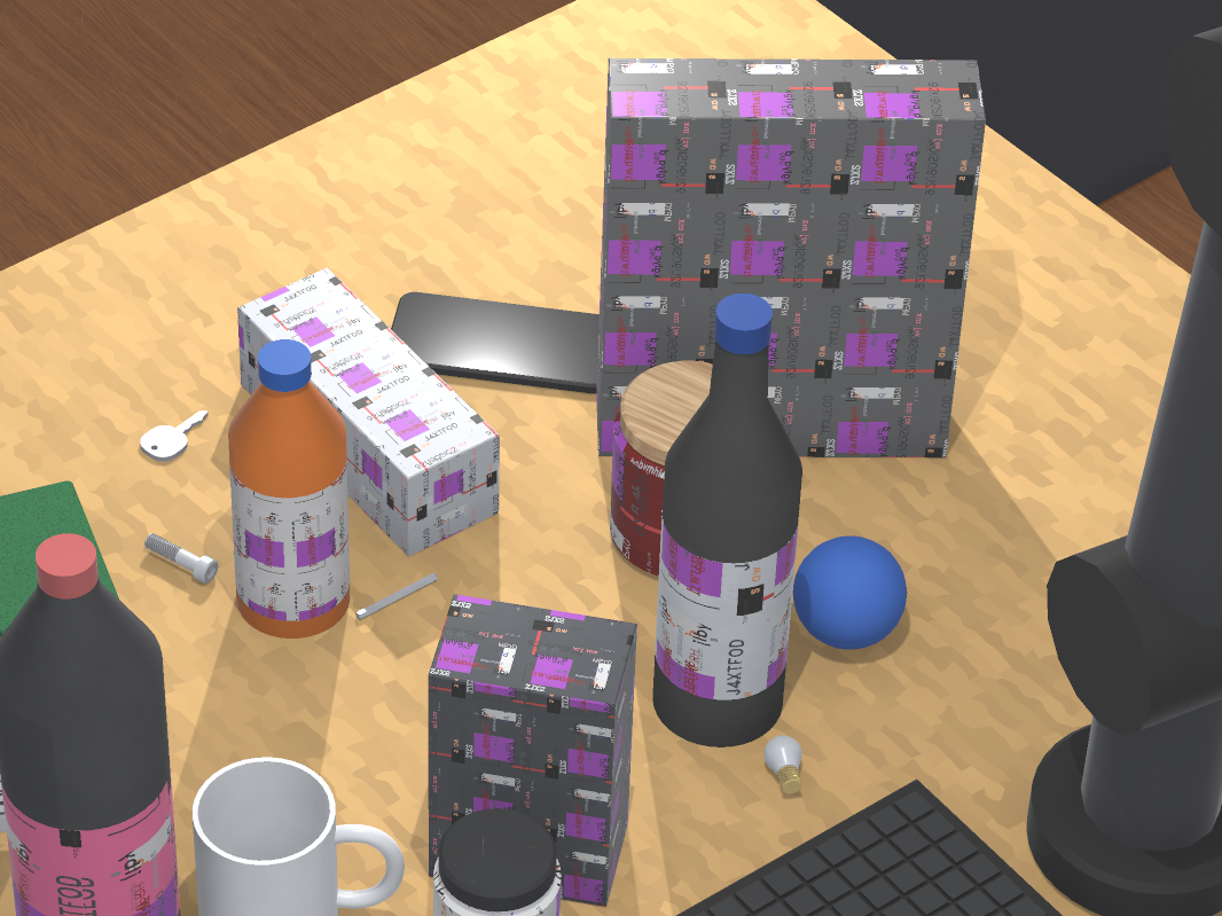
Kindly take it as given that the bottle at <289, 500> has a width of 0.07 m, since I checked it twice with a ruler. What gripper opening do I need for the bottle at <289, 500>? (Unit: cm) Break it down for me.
Real span = 7.0 cm (from the question)
Answer: 7.0 cm
